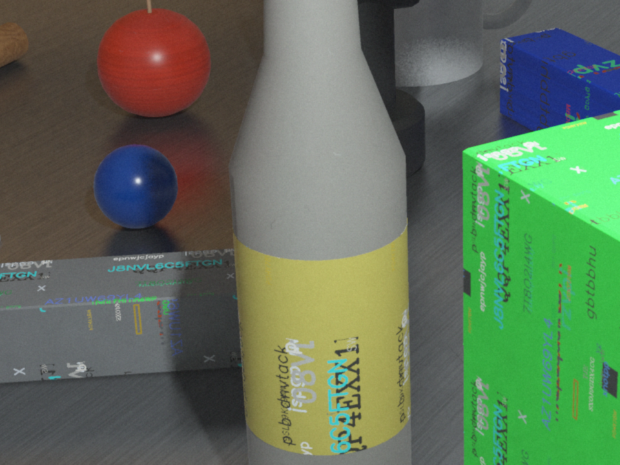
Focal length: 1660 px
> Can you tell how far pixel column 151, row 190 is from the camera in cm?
around 82.8cm
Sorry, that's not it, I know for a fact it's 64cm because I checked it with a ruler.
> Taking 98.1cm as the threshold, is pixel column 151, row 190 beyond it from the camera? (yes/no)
no
